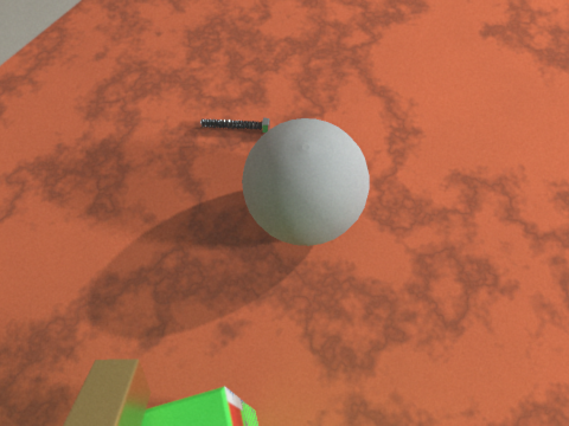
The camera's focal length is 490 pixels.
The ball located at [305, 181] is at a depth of 15.6 cm.
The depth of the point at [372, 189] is 20.2 cm.
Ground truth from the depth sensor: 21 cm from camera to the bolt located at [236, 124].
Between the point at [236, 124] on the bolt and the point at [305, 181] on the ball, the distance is 6.9 cm.
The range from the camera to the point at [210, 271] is 18.6 cm.
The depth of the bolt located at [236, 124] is 21 cm.
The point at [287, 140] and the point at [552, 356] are 11.9 cm apart.
